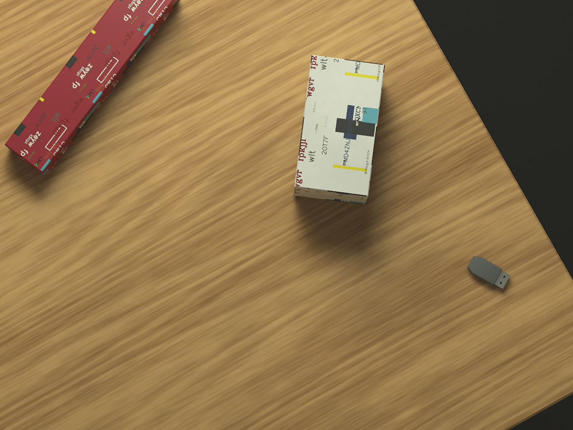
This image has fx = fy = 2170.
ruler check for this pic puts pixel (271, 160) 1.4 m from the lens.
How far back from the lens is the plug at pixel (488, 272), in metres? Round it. 1.4 m
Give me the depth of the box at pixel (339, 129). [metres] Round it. 1.3 m
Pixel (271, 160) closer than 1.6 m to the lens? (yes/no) yes
